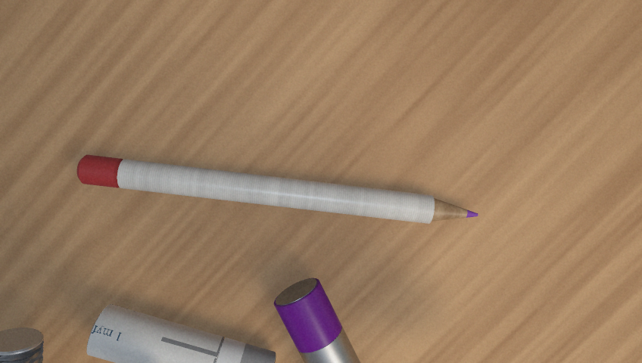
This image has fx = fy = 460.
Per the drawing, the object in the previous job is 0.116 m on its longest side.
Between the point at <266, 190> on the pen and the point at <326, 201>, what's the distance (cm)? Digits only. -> 1.7
